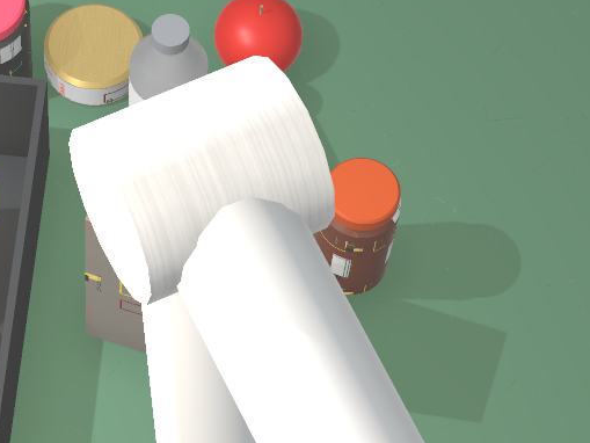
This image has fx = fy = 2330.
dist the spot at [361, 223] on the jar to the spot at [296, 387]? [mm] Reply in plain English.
approx 738 millimetres

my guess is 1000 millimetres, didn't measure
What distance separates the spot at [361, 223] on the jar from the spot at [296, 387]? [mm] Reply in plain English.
738 millimetres or so.

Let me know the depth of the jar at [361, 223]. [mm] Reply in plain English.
Maybe 1800 millimetres.

